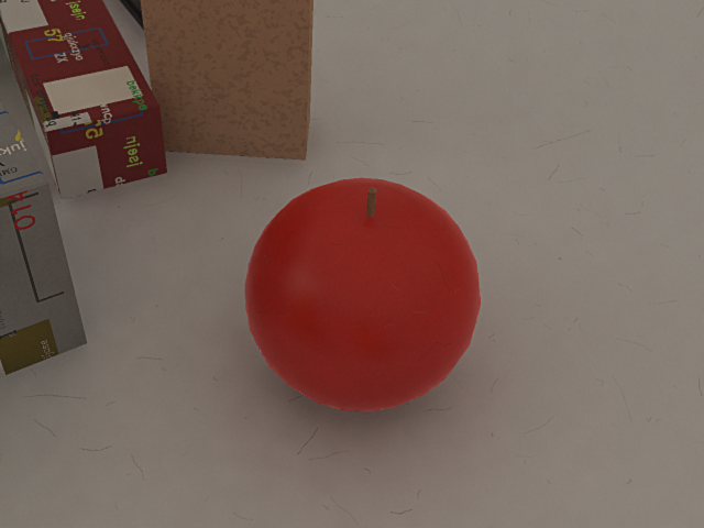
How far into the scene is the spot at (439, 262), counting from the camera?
0.278 meters

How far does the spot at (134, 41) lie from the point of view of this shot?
0.465 meters

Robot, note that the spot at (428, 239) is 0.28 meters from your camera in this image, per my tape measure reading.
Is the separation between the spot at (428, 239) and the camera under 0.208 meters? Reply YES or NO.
NO

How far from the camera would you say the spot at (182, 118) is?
0.393 meters

